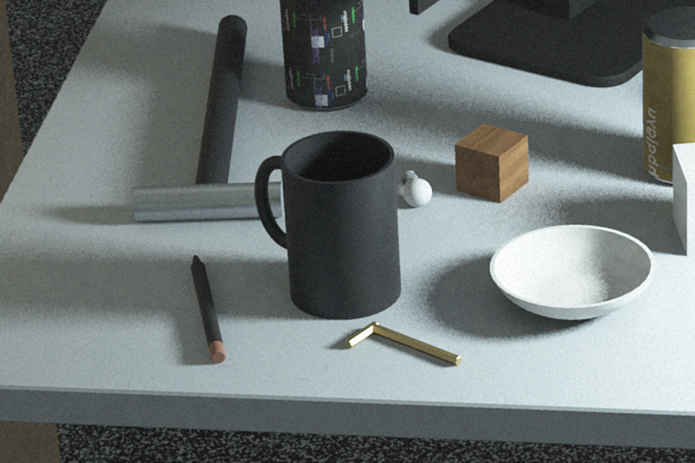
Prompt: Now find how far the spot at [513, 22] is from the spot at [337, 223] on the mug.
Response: 48 cm.

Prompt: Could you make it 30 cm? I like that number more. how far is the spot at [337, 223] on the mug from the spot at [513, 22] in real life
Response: 48 cm.

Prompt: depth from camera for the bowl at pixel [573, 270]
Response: 209 cm.

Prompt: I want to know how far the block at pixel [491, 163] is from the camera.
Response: 218 cm.

